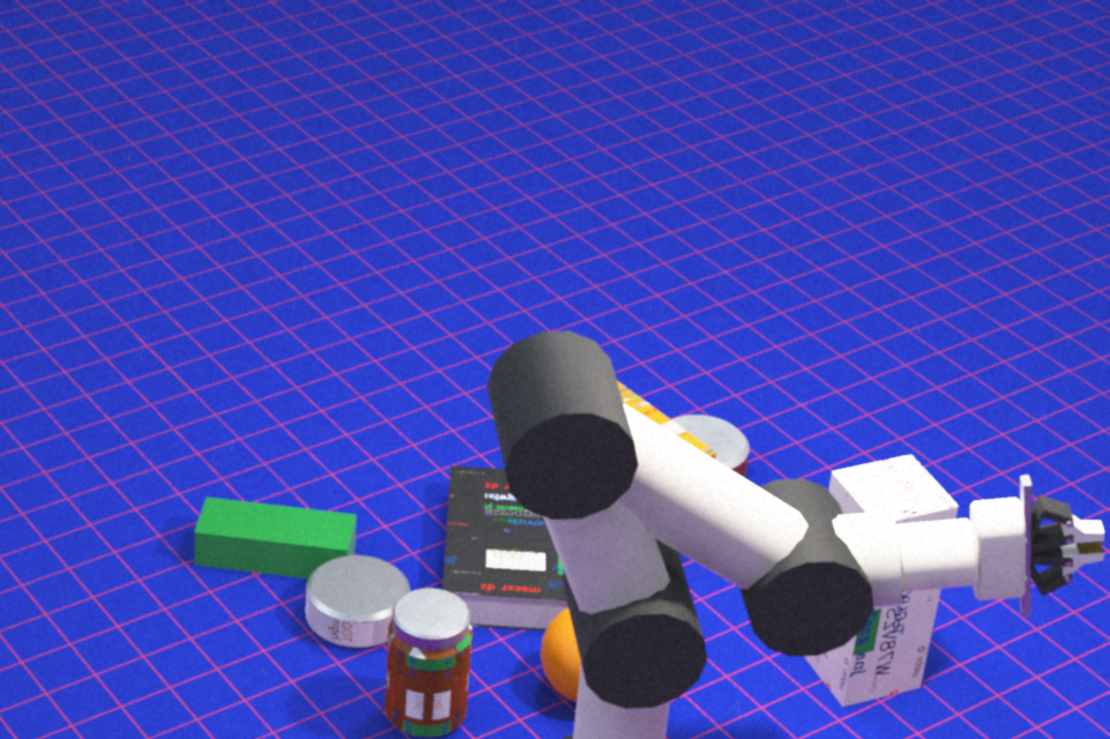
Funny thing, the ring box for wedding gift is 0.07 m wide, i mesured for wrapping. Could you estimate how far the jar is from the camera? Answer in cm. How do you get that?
Real span ~ 6.3 cm
Edge pixels: (387, 660), (469, 664)
Span in the image = sqrt((469 - 387)**2 + (664 - 660)**2) = 82 px
Focal length ~ 2520 px
Distance = focal length * real span / span in the image = 2520 * 6.3 / 82 = 193.6 cm
